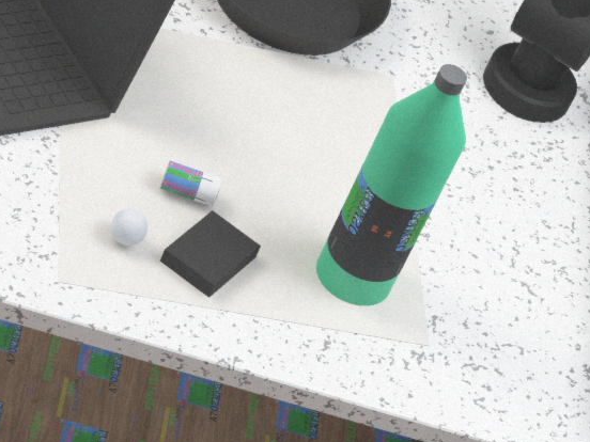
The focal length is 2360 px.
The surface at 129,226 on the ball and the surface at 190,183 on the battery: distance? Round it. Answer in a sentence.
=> Measured in 3D, the distance from the surface at 129,226 on the ball to the surface at 190,183 on the battery is 0.1 meters.
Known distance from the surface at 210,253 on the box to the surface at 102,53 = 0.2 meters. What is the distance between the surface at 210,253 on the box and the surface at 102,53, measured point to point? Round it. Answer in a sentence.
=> The 3D distance between the surface at 210,253 on the box and the surface at 102,53 comes to 0.2 meters.
